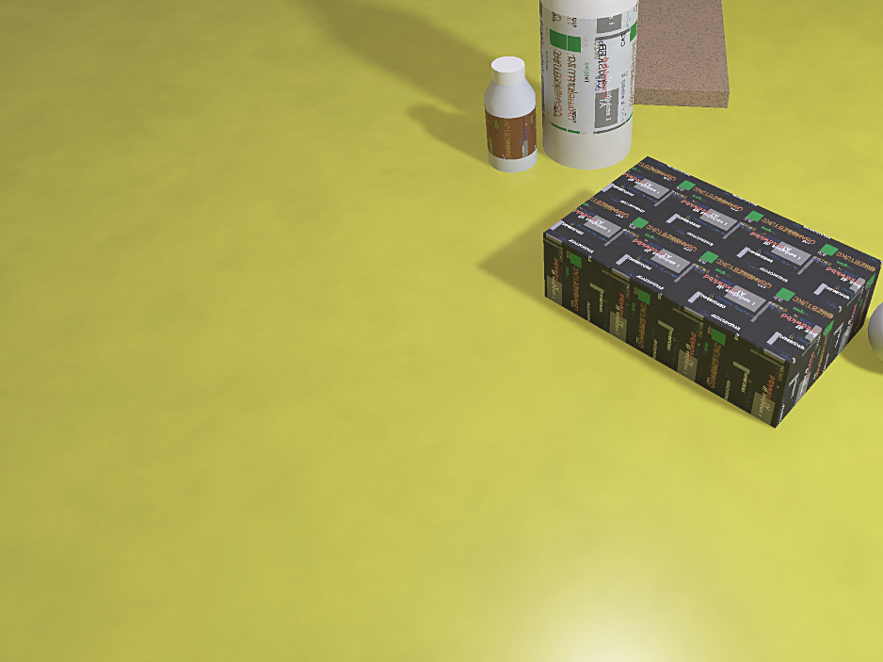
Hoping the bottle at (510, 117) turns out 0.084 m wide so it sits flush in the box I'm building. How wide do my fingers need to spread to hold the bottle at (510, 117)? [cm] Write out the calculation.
Depth ≈ 85.5 cm
Opposite edges: (484, 115), (535, 113)
Size in the image = √((535 - 484)² + (115 - 113)²) = 51 px
Focal length ≈ 930 px
Physical size = depth × size in the image / focal length = 85.5 × 51 / 930 = 4.7 cm
